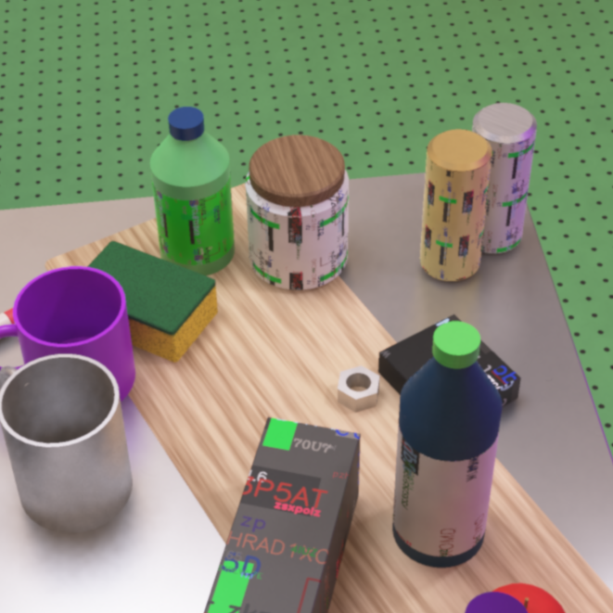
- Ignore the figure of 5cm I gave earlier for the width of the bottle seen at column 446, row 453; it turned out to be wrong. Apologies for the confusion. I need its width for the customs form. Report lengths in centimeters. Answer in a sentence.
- Width-wise, the bottle seen at column 446, row 453 comes in at 6.7cm.
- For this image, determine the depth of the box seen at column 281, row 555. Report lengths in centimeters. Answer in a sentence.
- Along the camera's viewing axis, the box seen at column 281, row 555 is 97.6cm out.
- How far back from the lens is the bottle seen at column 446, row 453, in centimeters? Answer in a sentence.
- The bottle seen at column 446, row 453 sits 95.3cm from the camera.
